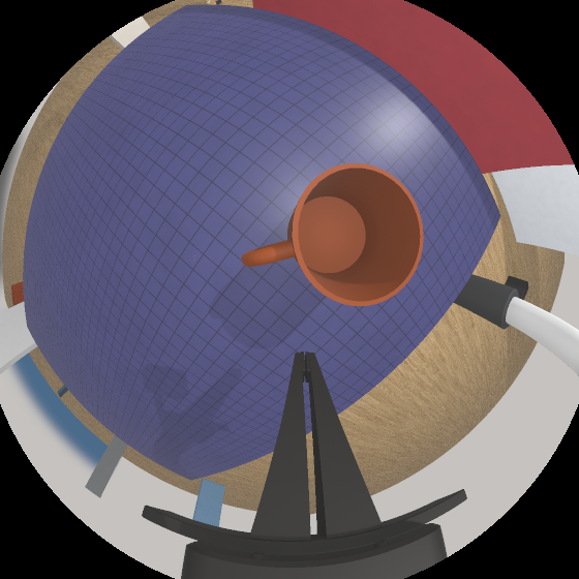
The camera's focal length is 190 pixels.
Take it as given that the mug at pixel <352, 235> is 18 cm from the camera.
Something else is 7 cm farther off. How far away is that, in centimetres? 25 cm.
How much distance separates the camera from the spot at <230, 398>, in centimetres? Approx. 23.7 cm.
